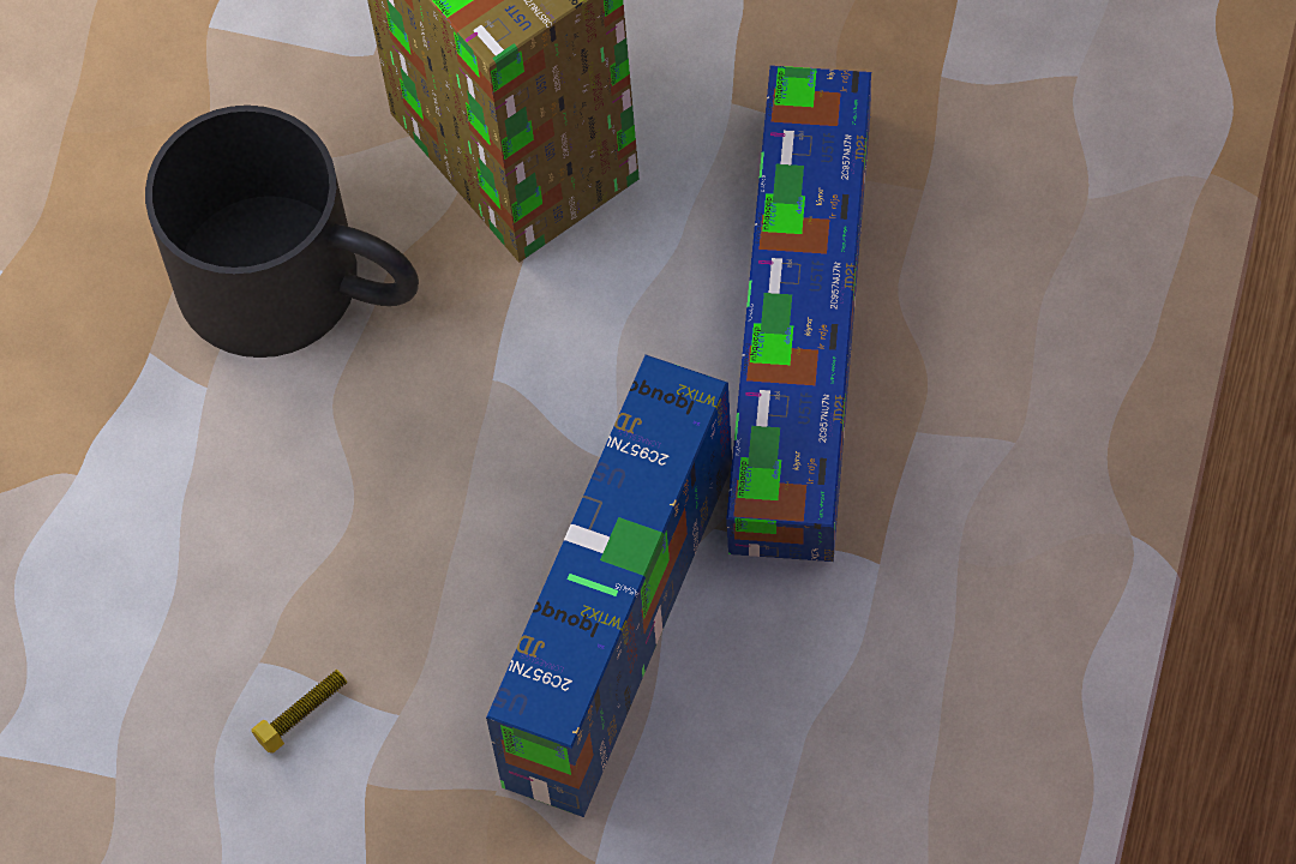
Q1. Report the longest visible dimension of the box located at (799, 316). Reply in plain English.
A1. Probably 22cm.

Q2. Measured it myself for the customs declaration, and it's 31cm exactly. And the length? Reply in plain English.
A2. 31cm end to end.

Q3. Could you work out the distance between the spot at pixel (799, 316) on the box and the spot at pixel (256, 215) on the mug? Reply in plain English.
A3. I get 35cm.

